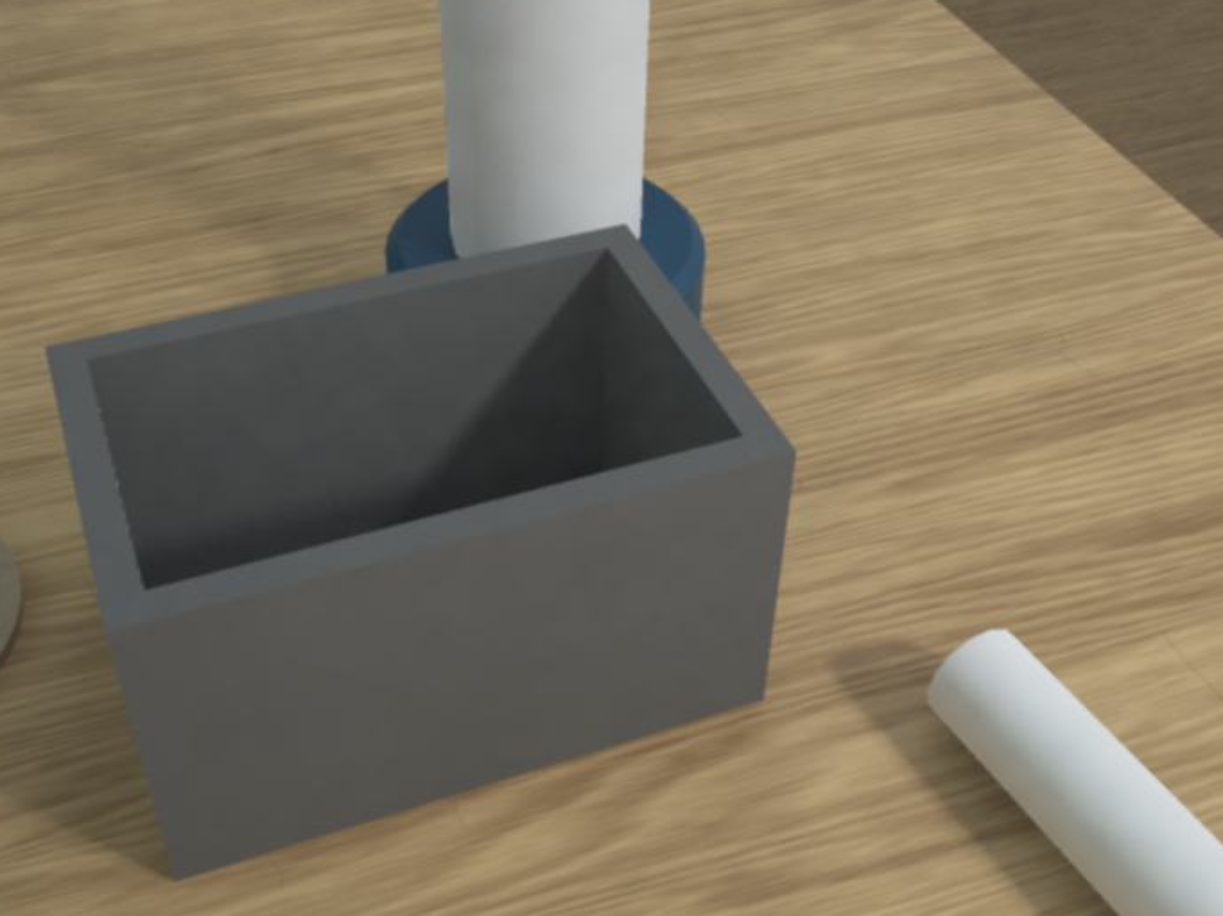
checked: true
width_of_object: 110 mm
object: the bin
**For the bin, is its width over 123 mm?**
no

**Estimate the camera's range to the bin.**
242 mm

